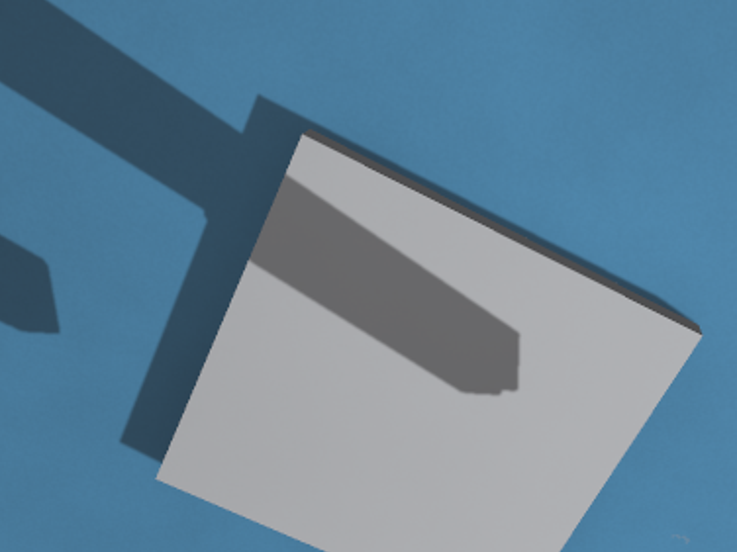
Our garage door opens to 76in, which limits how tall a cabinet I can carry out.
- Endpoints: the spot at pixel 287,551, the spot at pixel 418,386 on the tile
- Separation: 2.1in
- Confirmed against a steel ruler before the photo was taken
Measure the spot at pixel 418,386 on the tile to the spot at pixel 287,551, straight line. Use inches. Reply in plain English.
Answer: You said it's 2.1in.
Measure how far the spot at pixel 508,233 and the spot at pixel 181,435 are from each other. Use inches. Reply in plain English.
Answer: 3in
